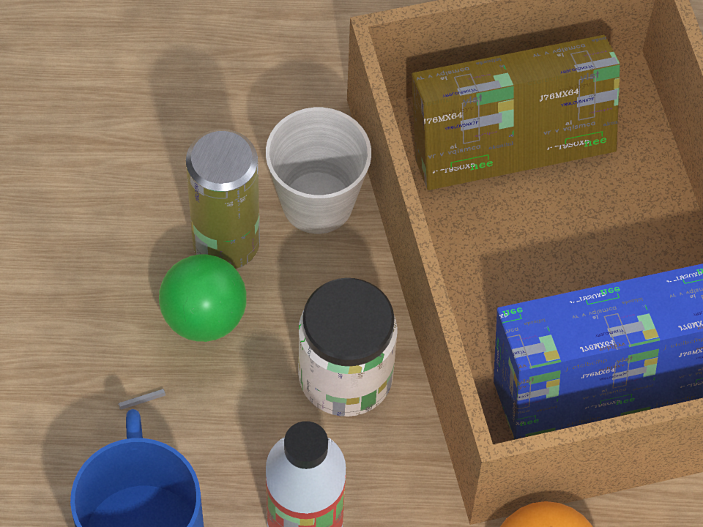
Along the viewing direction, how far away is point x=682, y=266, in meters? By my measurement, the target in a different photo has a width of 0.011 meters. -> Roughly 1.79 meters from the viewpoint.
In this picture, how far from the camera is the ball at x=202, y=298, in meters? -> I'd estimate 1.7 meters.
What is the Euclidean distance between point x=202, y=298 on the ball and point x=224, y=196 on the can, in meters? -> About 0.08 meters, straight-line.
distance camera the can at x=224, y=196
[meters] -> 1.67 meters or so.
